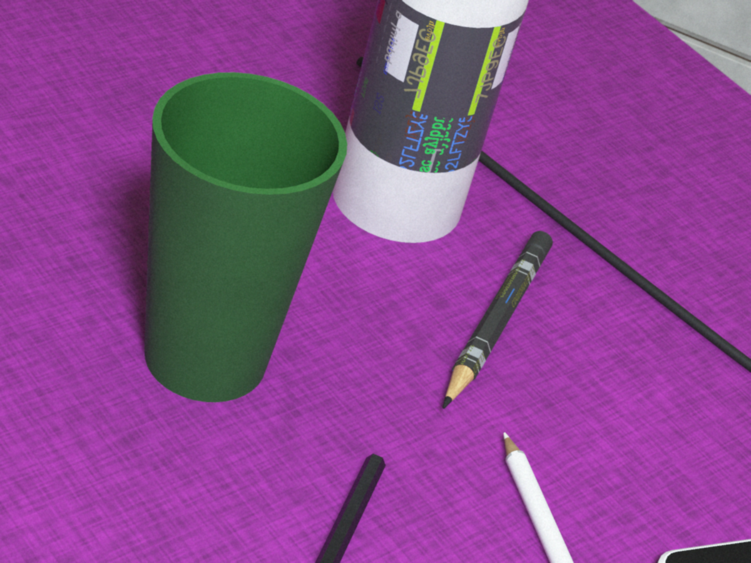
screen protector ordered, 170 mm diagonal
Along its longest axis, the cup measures 126 mm.
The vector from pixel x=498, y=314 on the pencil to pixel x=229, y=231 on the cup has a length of 166 mm.
